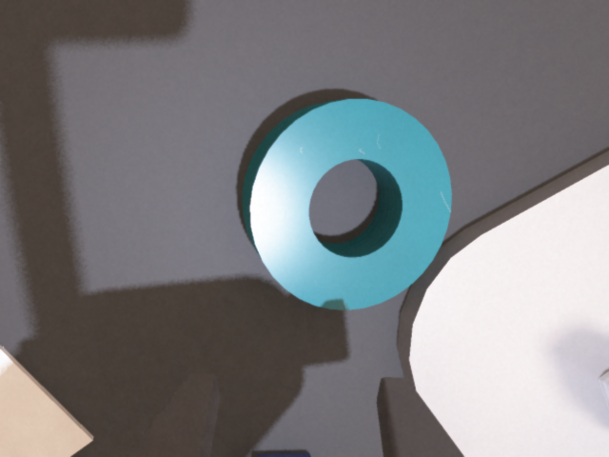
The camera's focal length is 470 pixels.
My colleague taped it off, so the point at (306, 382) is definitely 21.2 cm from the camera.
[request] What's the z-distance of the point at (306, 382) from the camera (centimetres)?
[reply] That's 21.2 cm.
